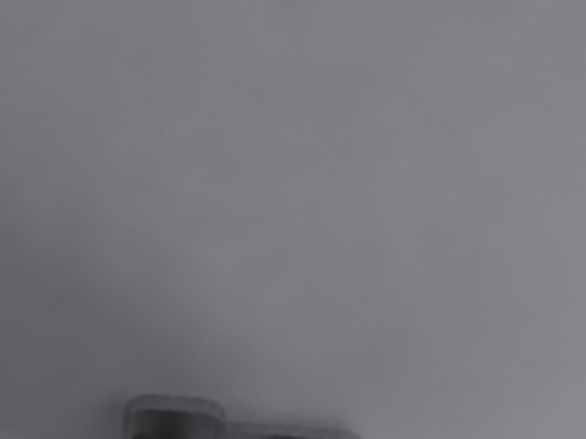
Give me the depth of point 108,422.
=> 129 mm
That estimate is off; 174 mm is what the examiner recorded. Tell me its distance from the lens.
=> 174 mm
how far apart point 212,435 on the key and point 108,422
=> 26 mm
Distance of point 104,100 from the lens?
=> 120 mm
